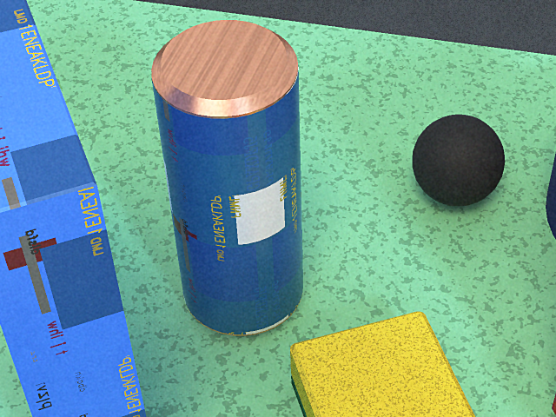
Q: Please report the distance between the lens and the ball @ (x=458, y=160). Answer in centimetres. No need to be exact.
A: 50 cm
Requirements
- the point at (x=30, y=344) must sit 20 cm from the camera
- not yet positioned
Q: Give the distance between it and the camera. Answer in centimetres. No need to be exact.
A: 34 cm
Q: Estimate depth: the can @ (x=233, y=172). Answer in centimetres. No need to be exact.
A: 41 cm
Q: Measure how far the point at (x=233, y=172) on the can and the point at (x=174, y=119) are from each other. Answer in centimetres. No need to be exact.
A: 3 cm
